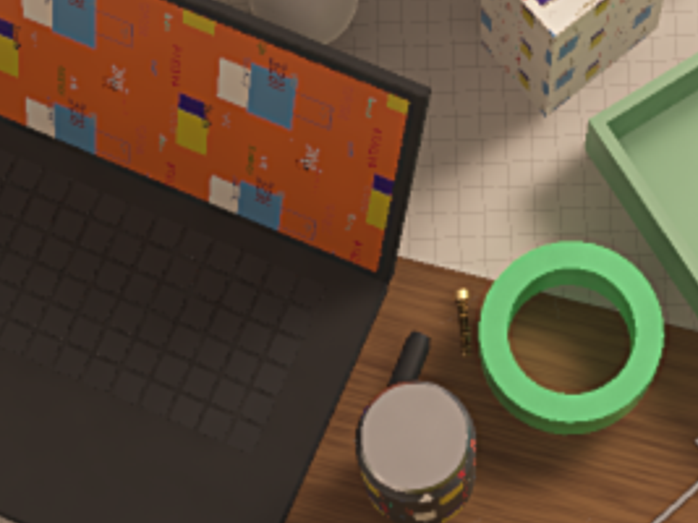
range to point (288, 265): 5 feet
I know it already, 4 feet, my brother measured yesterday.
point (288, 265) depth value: 4 feet
